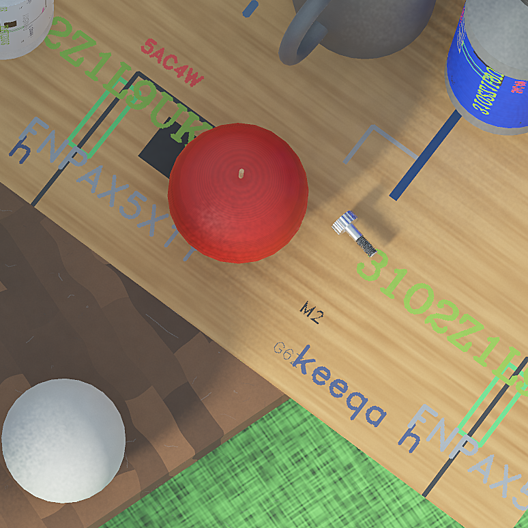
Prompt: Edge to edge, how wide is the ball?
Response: 0.07 m

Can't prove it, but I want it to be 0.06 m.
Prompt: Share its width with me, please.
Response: 0.07 m

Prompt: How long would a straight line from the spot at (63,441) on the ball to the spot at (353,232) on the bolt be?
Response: 0.21 m

